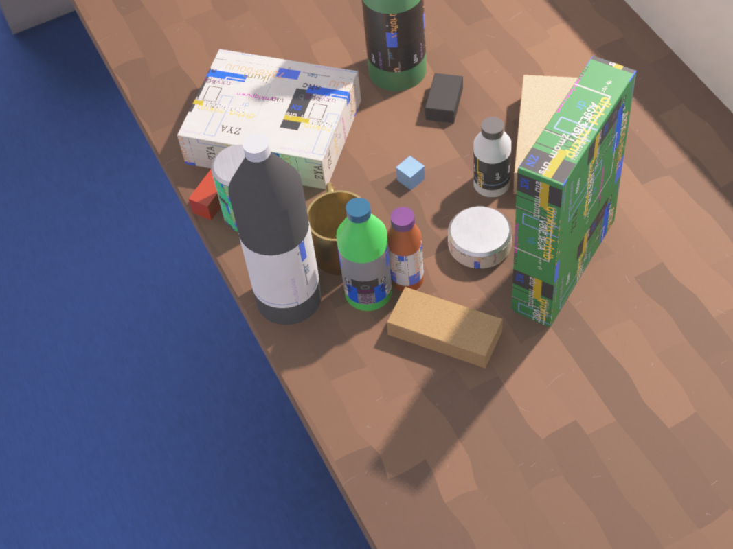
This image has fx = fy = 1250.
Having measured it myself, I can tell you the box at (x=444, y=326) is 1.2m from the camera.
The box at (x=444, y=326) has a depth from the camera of 1.2m.
